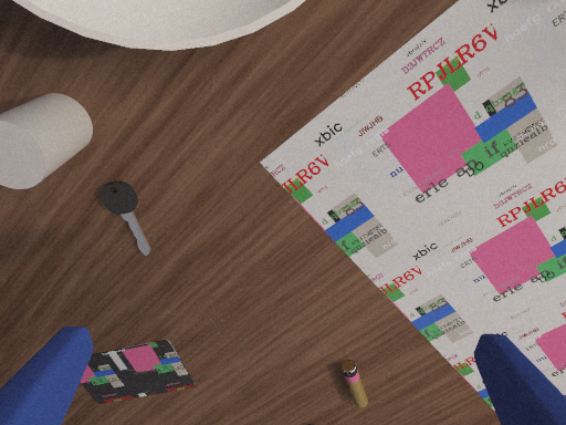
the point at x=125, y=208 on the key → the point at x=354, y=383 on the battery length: 8 inches
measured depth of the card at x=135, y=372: 12 inches
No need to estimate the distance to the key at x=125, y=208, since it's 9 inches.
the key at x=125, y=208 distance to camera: 9 inches
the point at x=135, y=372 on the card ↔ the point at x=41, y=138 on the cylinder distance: 8 inches
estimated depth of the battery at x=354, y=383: 11 inches
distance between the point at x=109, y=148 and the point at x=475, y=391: 13 inches
